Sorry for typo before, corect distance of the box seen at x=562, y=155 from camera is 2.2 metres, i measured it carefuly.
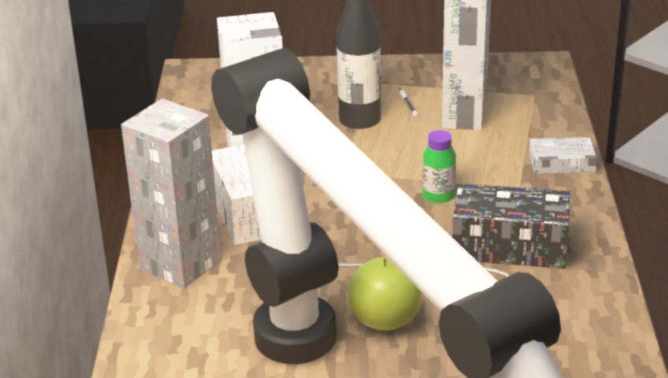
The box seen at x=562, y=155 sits 2.2 metres from the camera.
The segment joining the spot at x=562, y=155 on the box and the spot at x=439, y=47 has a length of 2.3 metres.
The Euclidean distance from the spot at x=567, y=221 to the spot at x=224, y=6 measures 3 metres.
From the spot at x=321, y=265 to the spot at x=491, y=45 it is 2.8 metres.
